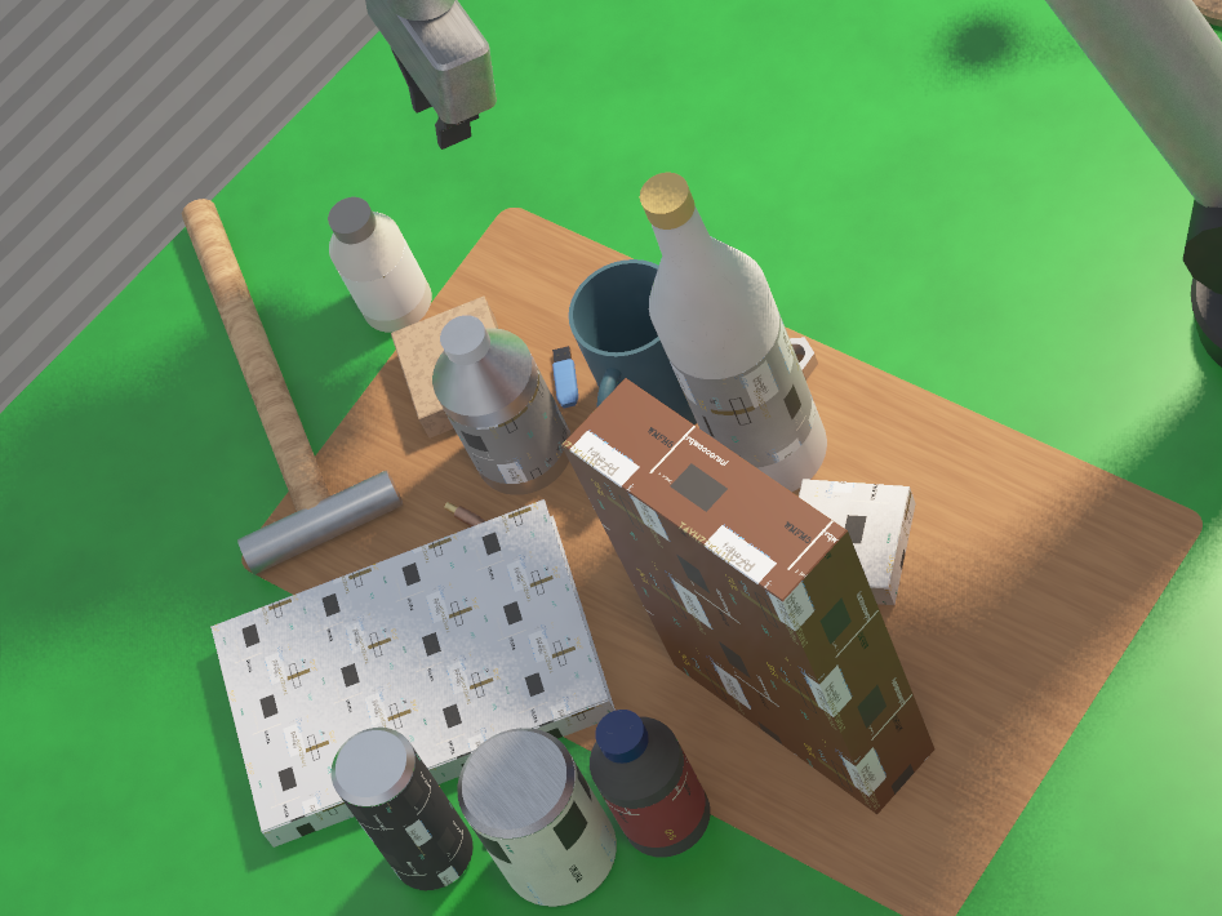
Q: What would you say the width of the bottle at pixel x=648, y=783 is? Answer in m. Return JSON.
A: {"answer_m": 0.06}
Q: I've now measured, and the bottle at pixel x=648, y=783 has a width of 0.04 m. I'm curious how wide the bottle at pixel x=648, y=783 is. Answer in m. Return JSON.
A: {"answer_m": 0.04}
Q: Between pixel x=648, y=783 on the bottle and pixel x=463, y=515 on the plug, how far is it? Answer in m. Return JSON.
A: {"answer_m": 0.22}
